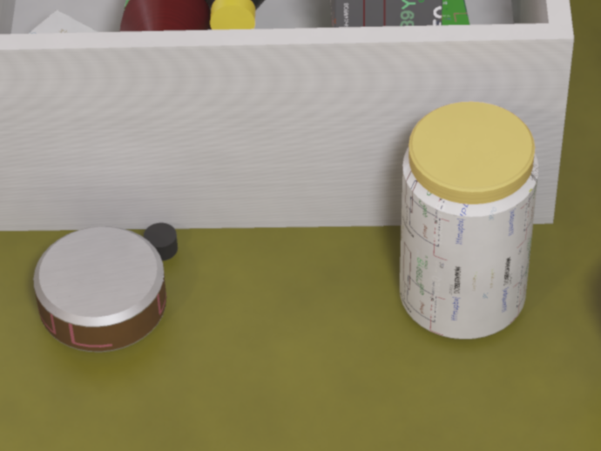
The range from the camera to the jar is 1.22 metres.
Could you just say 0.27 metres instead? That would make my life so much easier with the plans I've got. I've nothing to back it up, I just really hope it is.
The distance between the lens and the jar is 1.22 metres.
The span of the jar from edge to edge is 0.08 metres.
